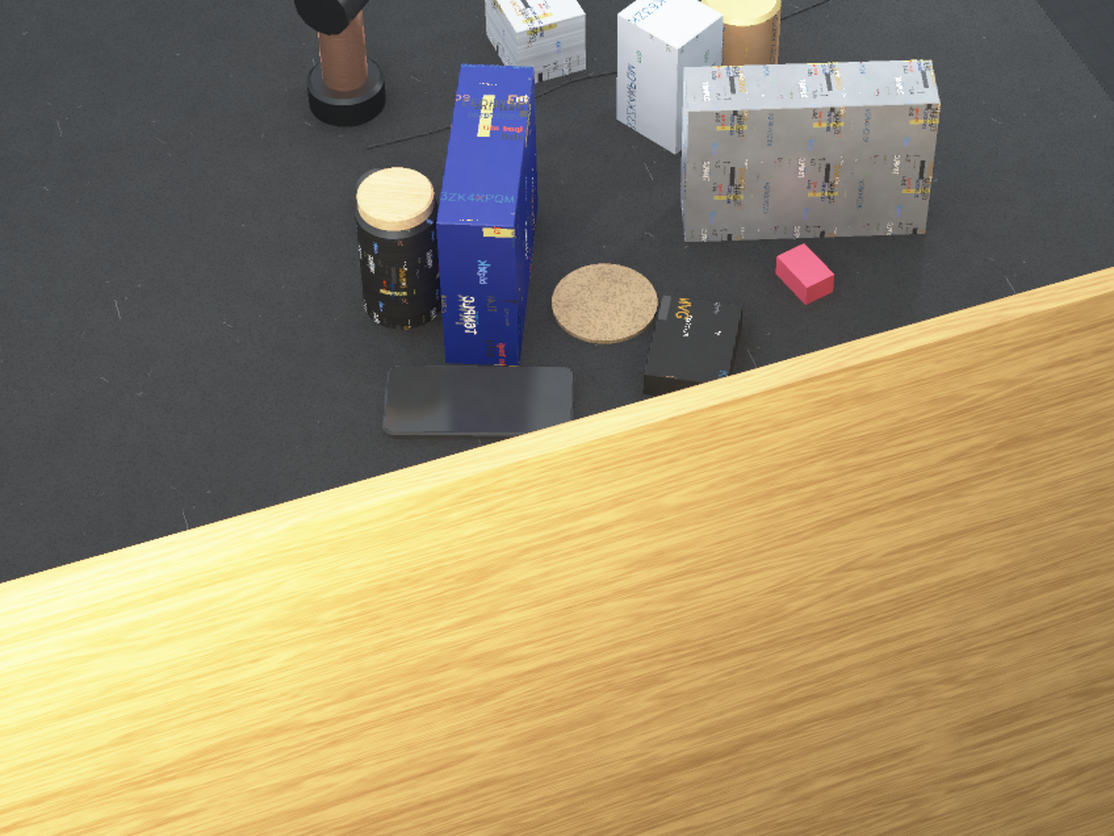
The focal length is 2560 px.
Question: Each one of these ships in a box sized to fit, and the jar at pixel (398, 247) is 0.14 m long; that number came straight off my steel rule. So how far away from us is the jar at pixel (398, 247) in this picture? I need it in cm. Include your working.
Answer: True span = 14.0 cm (from the question)
Edges: (395, 168), (400, 327)
Apparent span = sqrt((400 - 395)**2 + (327 - 168)**2) = 159 px
Distance = focal length * true span / apparent span = 2560 * 14.0 / 159 = 225.4 cm
